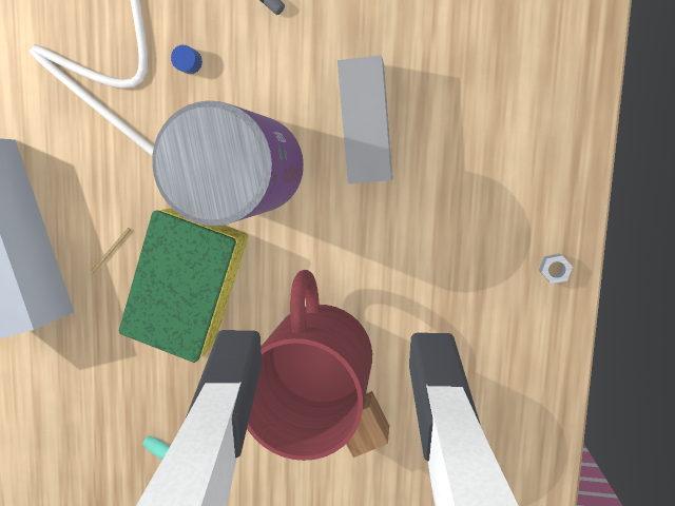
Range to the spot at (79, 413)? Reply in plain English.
Roughly 0.496 metres.
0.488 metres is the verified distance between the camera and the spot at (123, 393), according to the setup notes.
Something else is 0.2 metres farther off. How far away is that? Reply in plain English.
That would be 0.688 metres.
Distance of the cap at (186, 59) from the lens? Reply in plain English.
0.423 metres from the camera.
